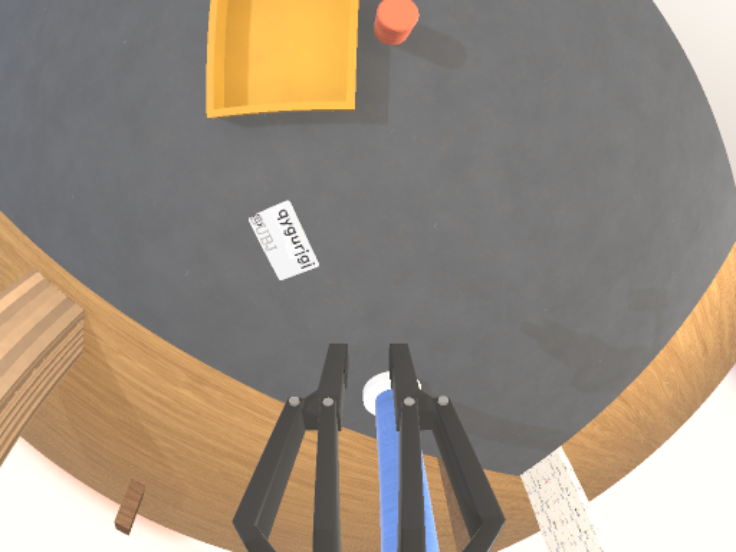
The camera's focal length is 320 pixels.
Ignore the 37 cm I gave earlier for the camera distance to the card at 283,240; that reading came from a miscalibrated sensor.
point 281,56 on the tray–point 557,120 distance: 32 cm.
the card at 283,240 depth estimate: 35 cm.
